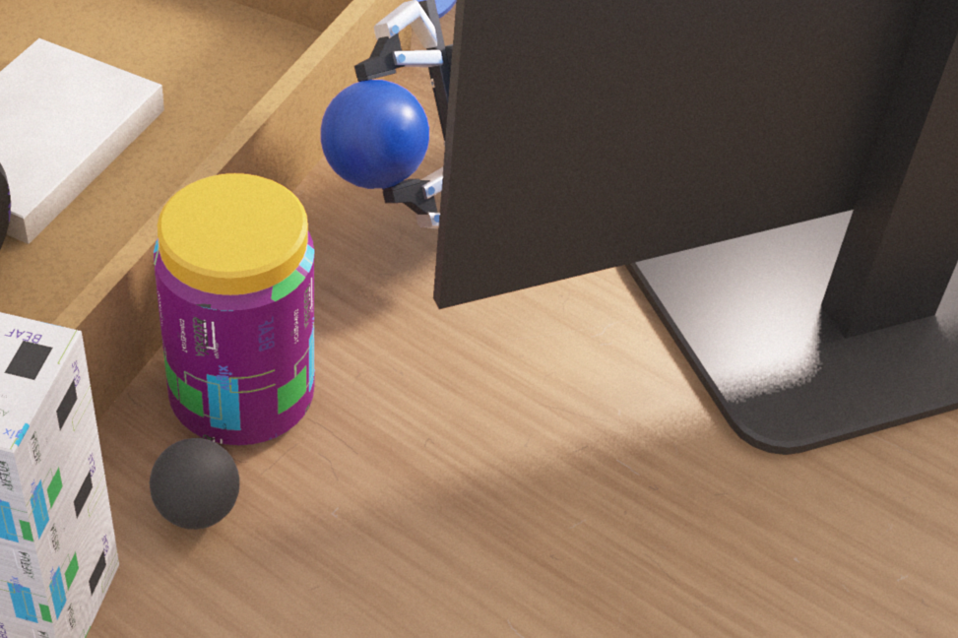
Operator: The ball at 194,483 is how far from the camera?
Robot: ~0.701 meters.
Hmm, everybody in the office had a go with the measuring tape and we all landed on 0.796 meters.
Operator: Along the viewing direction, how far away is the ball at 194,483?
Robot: 0.796 meters.
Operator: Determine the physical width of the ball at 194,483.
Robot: ~0.047 meters.
